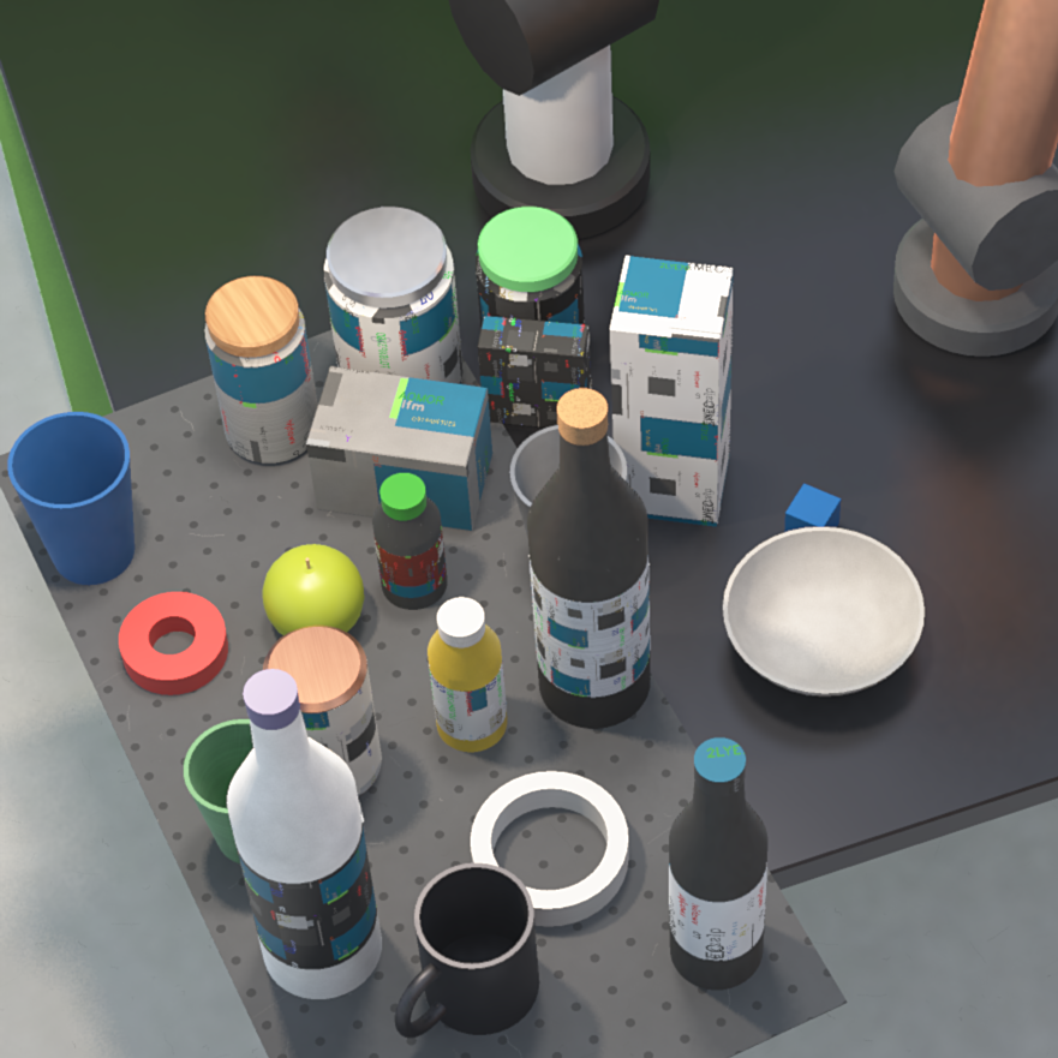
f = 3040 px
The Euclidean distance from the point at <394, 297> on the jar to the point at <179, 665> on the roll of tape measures 0.9 feet.
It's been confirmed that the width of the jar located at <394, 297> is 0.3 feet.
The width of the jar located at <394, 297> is 0.3 feet.
